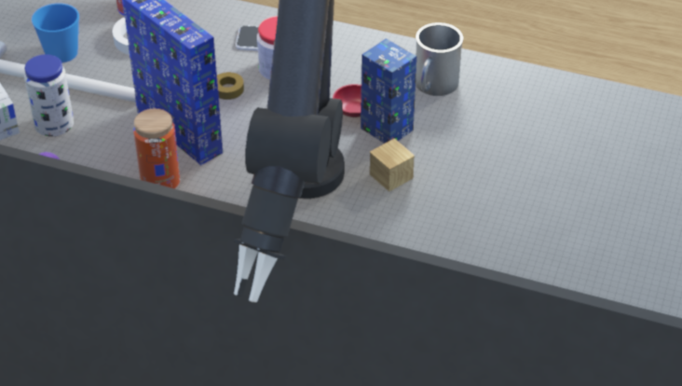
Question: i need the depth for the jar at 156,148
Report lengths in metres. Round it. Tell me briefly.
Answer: That's 2.4 m.

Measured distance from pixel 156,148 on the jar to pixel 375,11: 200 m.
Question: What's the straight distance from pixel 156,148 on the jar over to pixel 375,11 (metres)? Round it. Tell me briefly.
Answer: That 200 m doesn't fit this picture. I'd estimate 1.7 m.

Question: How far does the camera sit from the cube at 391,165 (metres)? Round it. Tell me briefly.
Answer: Maybe 2.4 m.

